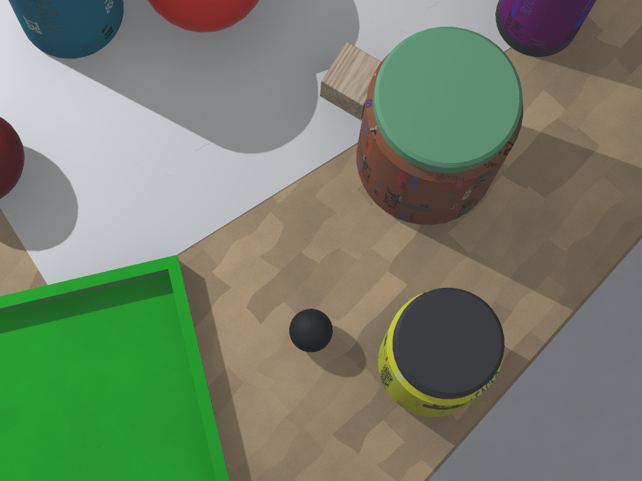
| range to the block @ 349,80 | 850 mm |
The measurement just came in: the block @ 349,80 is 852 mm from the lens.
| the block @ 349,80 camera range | 852 mm |
